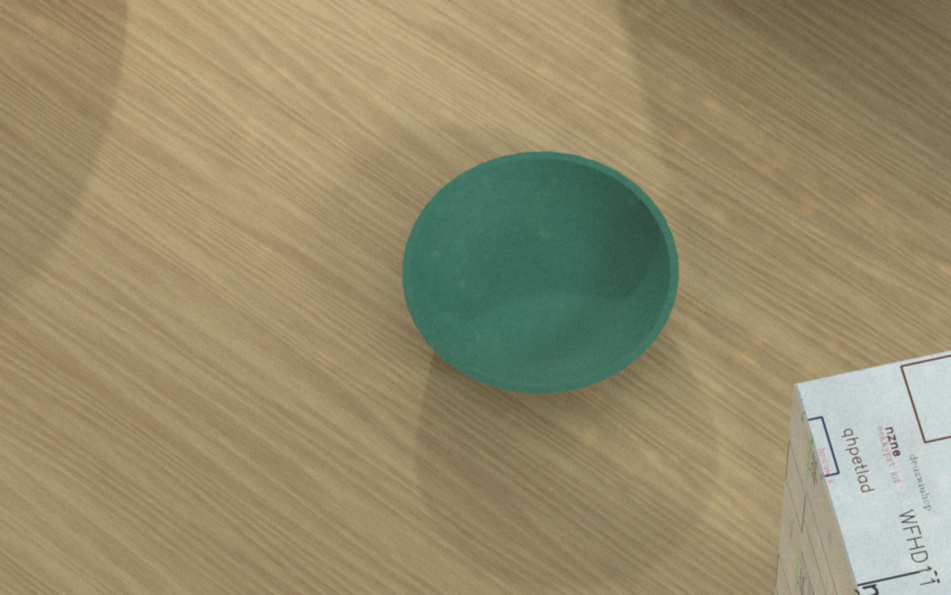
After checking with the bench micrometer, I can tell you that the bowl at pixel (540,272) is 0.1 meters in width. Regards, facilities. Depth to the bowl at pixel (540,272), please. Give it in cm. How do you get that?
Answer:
Actual span = 10.0 cm (as stated)
Opposite edges: (402, 277), (679, 267)
Span in pixels = sqrt((679 - 402)^2 + (277 - 267)^2) = 277 px
Focal length ≈ 3940 px
Distance from the camera = focal length * actual span / span in pixels = 3940 * 10.0 / 277 = 142.2 cm
